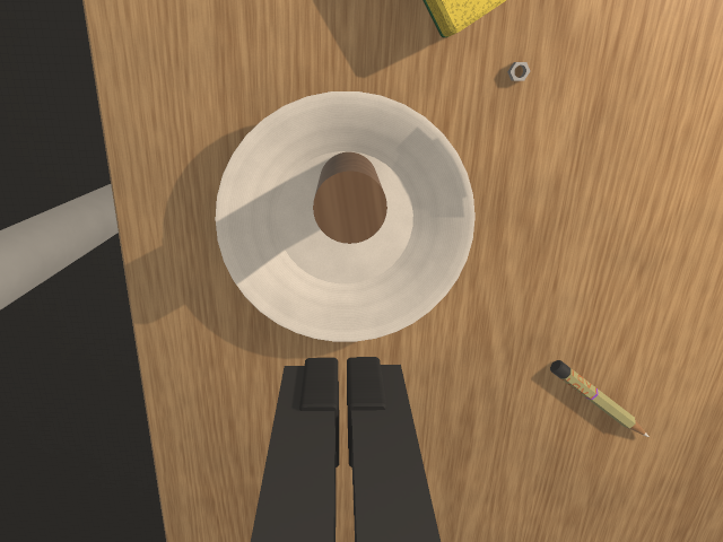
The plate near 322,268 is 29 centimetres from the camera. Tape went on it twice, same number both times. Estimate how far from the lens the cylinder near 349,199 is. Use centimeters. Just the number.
21
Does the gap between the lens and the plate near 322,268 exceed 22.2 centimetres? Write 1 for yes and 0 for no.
1
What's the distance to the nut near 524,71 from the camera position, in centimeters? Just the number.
25.5
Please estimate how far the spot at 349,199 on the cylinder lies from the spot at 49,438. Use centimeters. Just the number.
140.7
